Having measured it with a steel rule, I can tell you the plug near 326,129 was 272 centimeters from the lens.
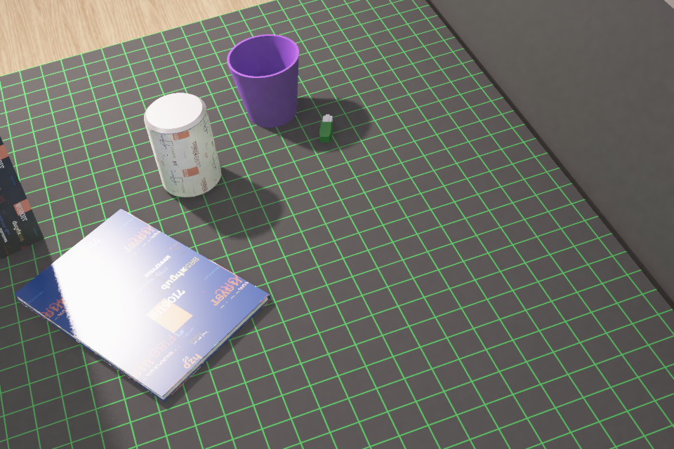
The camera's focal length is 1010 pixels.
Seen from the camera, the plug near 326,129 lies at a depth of 272 centimeters.
